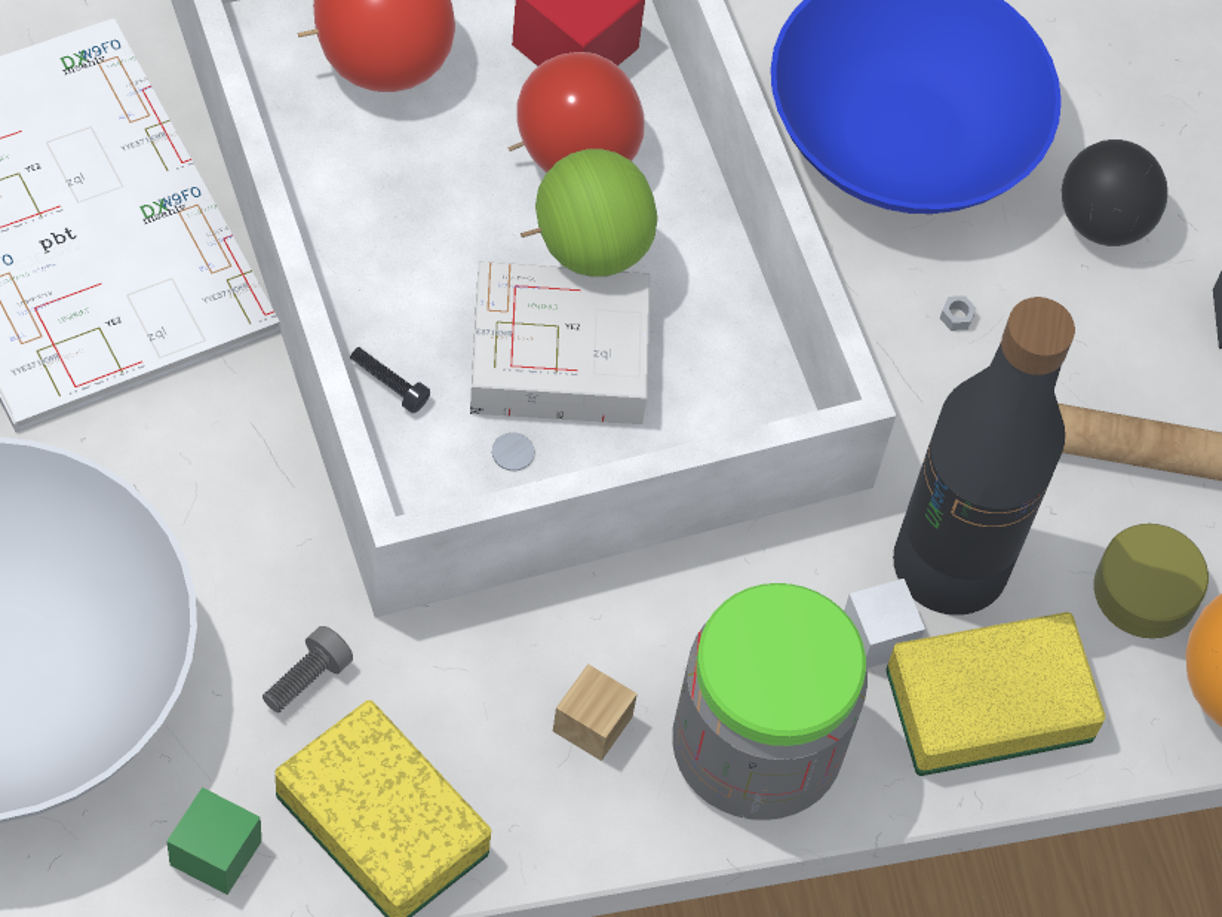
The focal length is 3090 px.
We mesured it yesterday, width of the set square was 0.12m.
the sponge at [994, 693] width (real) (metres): 0.07
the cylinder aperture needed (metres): 0.05
